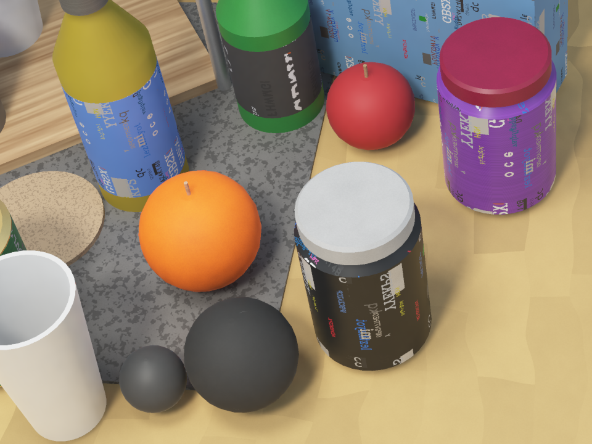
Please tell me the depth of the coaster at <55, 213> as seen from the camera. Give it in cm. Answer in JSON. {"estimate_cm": 93}
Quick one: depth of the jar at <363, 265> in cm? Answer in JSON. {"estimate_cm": 74.4}
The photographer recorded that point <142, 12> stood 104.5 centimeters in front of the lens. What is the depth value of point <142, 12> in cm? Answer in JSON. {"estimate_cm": 104.5}
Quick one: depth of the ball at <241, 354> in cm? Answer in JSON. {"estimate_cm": 76.4}
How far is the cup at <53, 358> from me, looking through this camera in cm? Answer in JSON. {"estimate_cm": 74.6}
